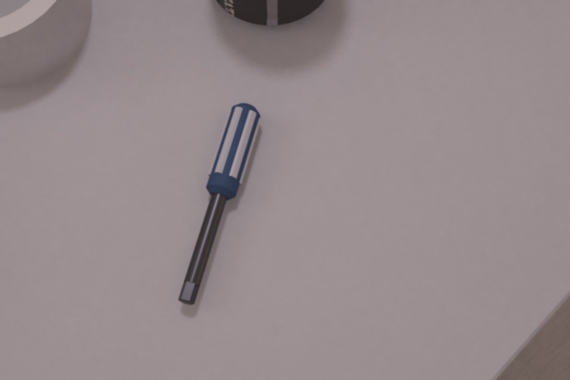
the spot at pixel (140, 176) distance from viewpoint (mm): 422
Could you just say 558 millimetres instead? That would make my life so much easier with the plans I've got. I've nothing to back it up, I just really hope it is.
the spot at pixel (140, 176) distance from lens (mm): 422
